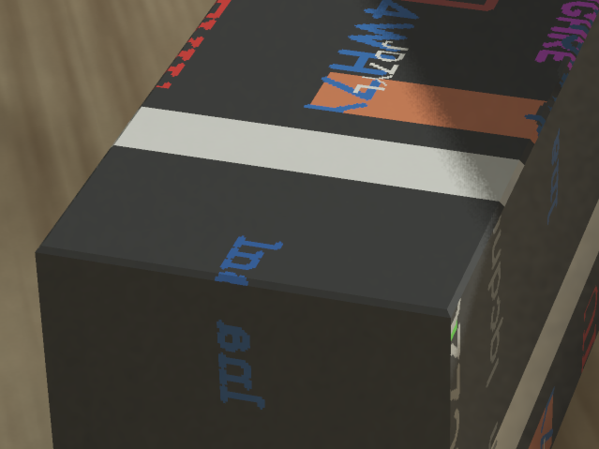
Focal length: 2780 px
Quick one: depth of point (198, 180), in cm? 42.3cm.
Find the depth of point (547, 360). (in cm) 47cm.
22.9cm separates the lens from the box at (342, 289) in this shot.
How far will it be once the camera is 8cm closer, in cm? 14.9cm.
